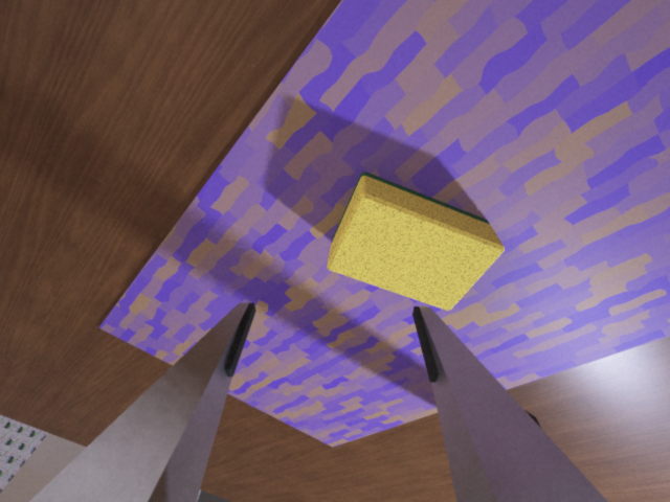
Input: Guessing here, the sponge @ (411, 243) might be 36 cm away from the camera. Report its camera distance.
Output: 18.7 cm
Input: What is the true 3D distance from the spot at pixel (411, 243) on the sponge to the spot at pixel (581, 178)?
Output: 11.5 cm
